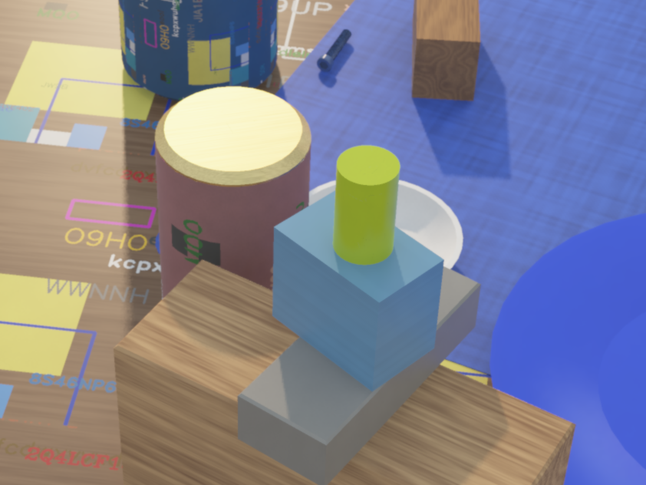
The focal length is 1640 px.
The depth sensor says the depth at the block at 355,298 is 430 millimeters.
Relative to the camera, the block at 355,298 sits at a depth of 430 millimeters.
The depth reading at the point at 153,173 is 646 millimeters.
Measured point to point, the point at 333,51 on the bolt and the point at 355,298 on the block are 289 millimeters apart.
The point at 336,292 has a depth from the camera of 435 millimeters.
